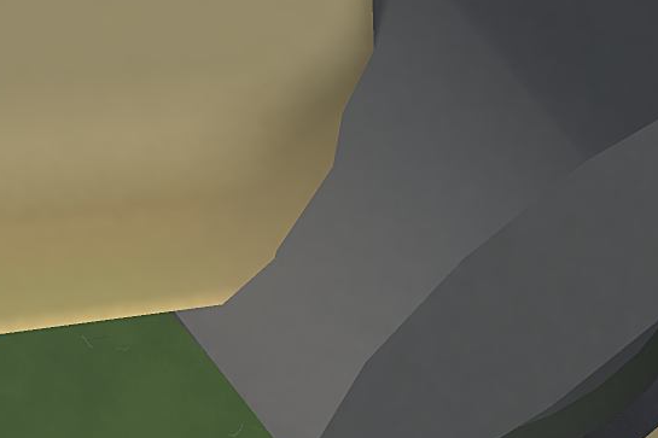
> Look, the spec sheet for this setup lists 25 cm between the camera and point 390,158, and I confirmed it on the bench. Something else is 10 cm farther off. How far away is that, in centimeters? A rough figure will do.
35 cm
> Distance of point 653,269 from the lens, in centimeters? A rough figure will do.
28 cm
